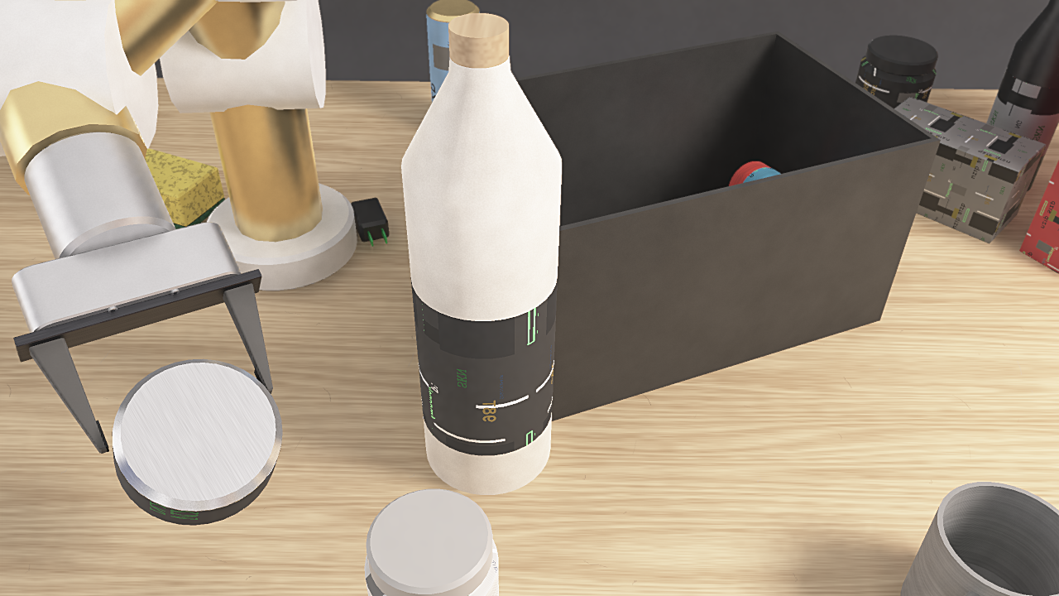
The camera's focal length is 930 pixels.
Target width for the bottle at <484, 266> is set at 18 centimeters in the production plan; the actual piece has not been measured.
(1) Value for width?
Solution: My estimate is 8.4 centimeters.
